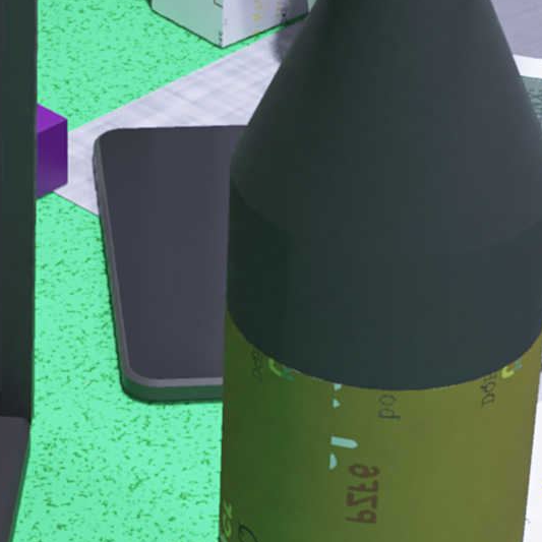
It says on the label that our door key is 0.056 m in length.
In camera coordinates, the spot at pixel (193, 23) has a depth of 1.143 m.
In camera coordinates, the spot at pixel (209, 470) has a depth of 0.913 m.
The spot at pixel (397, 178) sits 0.666 m from the camera.
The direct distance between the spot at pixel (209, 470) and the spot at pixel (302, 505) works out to 0.203 m.
